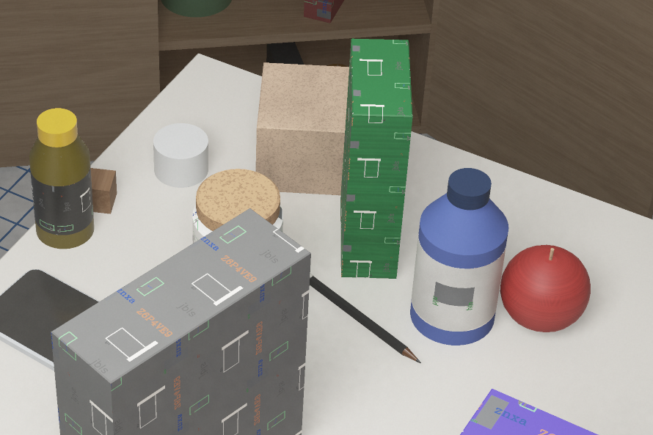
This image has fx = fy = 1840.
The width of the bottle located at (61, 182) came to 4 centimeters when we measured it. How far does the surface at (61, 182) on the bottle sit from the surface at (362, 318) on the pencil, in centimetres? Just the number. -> 22.3
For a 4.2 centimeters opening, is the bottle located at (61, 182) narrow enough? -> yep
